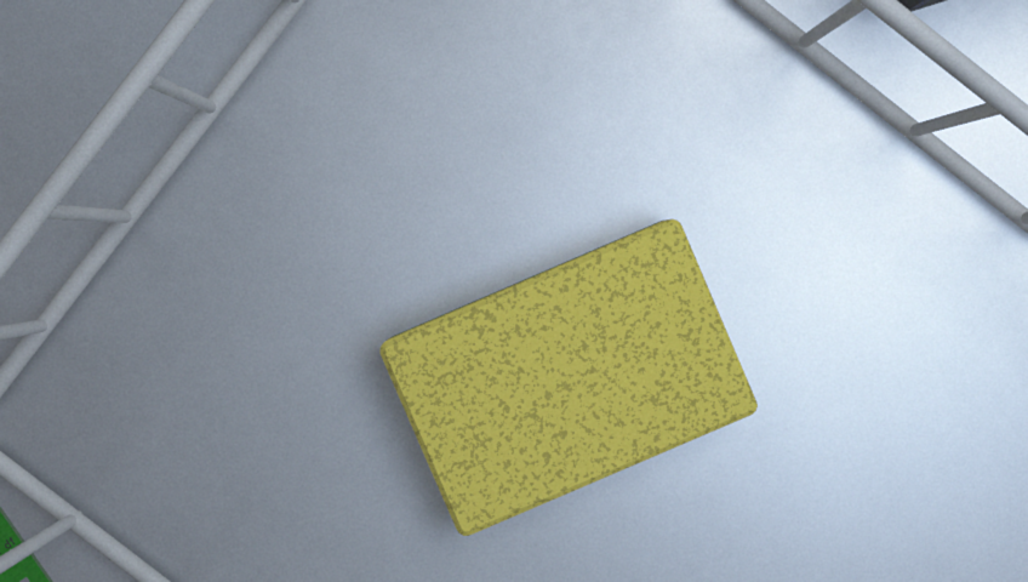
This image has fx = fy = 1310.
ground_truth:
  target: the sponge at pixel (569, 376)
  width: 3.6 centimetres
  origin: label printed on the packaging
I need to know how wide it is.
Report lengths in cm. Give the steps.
Physical span = 3.6 cm, as given
No estimate is needed, so the answer is 3.6 cm.
